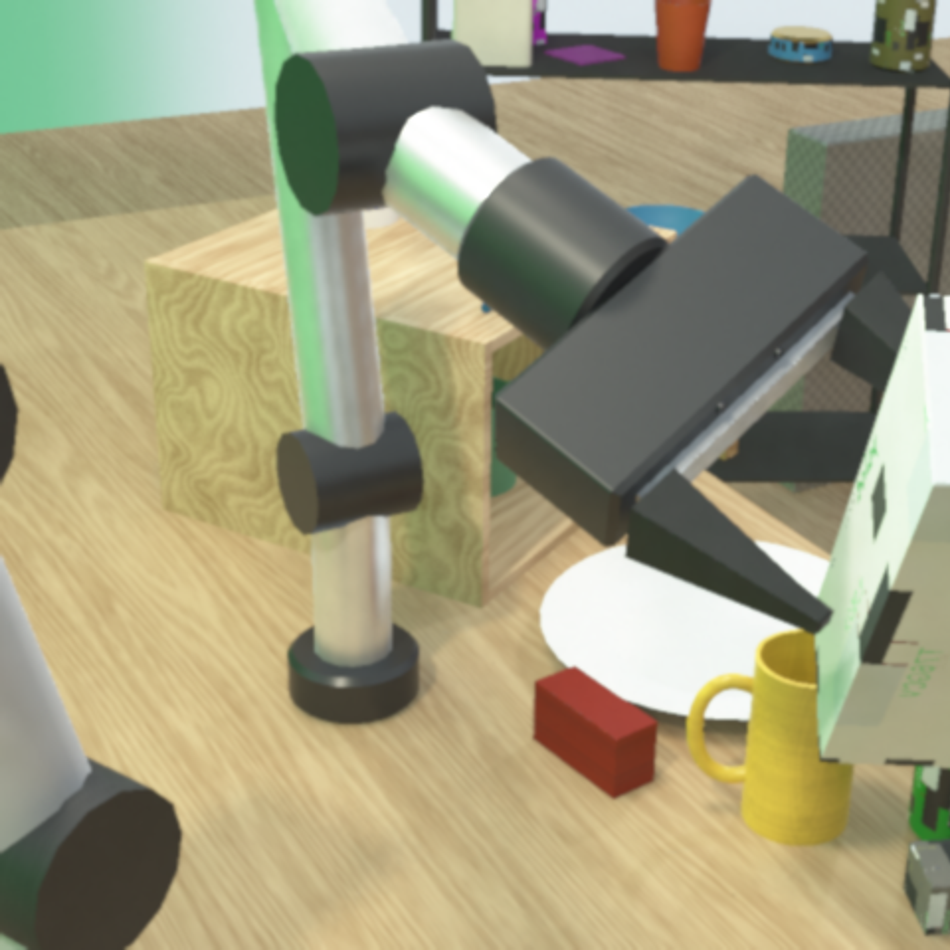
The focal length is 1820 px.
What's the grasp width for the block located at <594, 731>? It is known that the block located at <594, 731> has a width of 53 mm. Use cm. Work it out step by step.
Physical span = 5.3 cm, as given
No estimate is needed, so the answer is 5.3 cm.
